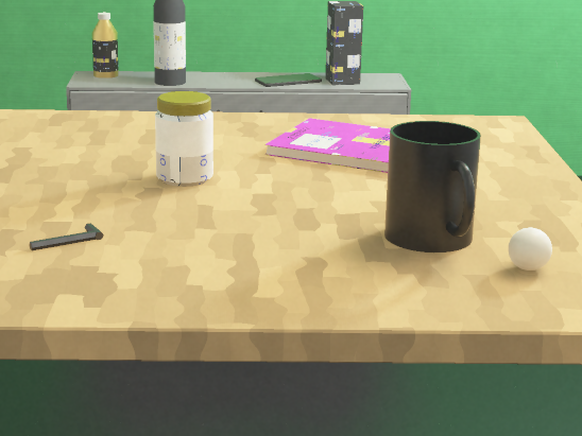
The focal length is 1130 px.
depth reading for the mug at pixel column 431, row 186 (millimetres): 1072
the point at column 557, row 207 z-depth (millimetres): 1228
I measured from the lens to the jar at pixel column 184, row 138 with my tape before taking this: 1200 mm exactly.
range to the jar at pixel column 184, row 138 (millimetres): 1200
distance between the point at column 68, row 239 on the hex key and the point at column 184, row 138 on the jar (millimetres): 203
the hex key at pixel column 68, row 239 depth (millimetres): 1053
